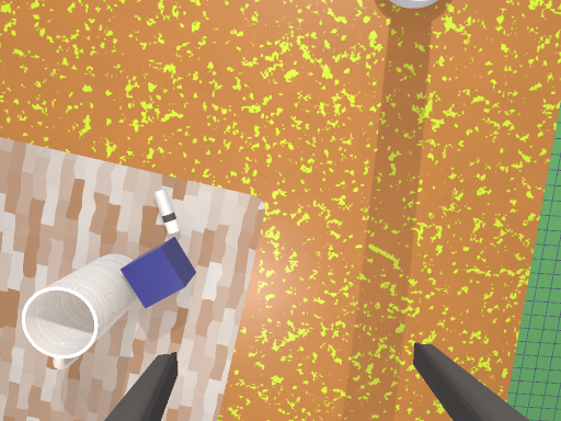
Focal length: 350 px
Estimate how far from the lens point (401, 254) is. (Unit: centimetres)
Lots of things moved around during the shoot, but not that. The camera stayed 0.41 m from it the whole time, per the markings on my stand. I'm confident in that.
41cm.

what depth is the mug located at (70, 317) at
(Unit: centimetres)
36.6cm.

